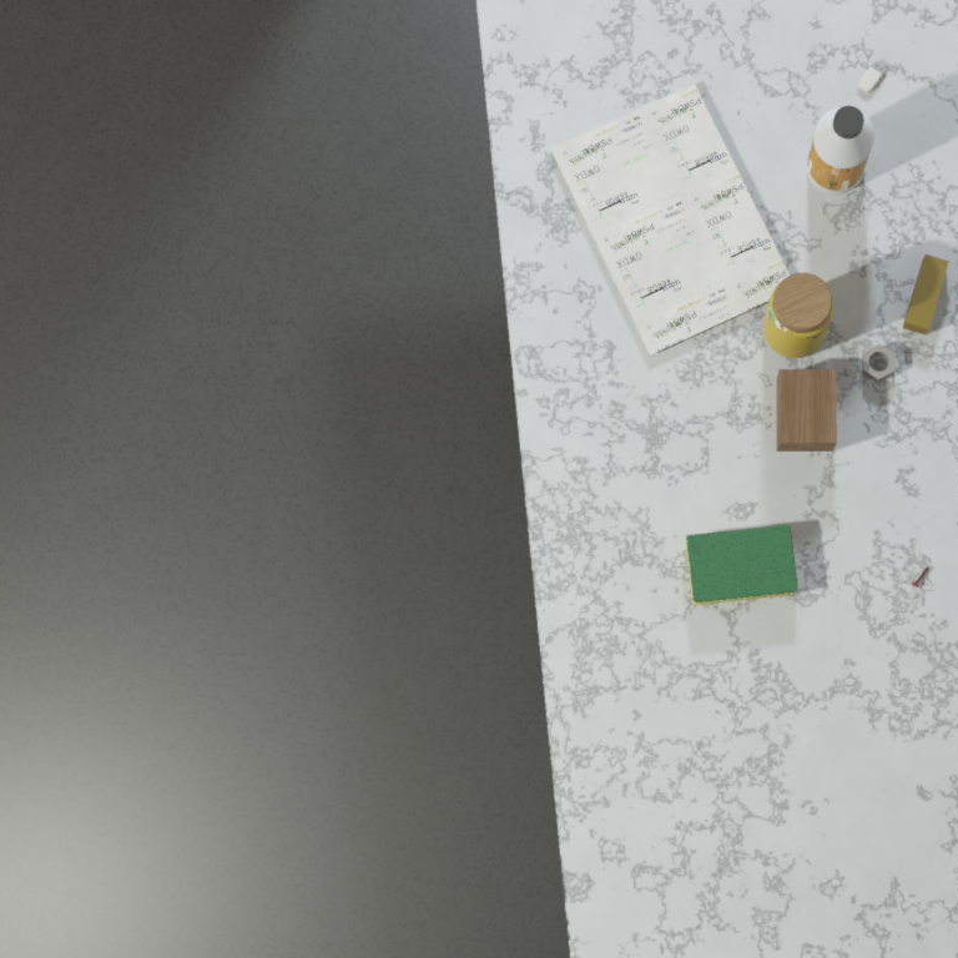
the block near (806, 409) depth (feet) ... 7.4
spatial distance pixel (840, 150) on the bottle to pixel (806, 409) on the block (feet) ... 0.9
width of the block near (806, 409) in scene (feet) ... 0.2
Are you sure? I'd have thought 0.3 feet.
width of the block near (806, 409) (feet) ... 0.2
